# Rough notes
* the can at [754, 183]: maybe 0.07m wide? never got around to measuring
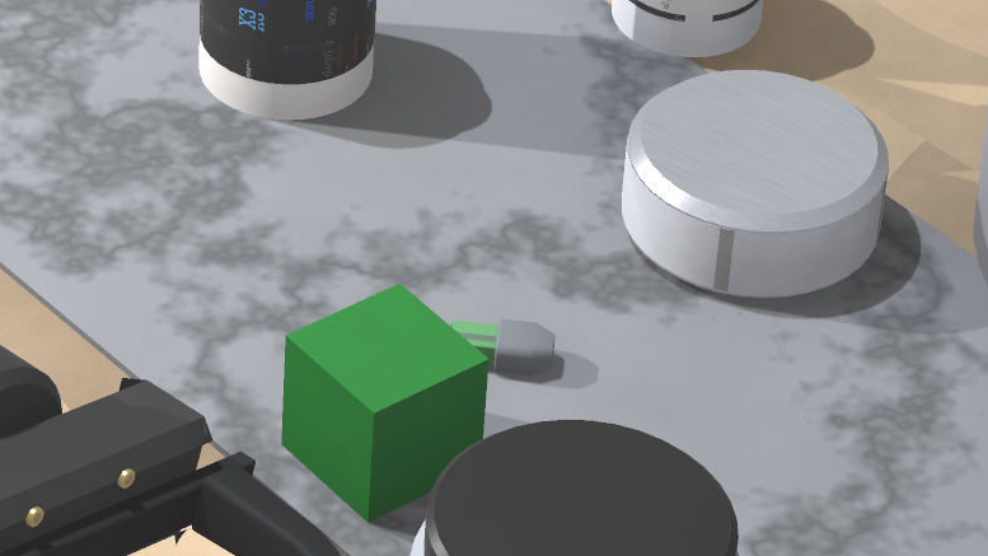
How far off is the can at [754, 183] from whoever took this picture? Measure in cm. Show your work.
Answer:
Physical span: about 8.4 cm
Opposite edges: (625, 170), (884, 198)
Span in pixels = sqrt((884 - 625)^2 + (198 - 170)^2) = 261 px
Focal length: about 4600 px
Distance from the camera = focal length * physical span / span in pixels = 4600 * 8.4 / 261 = 148.0 cm
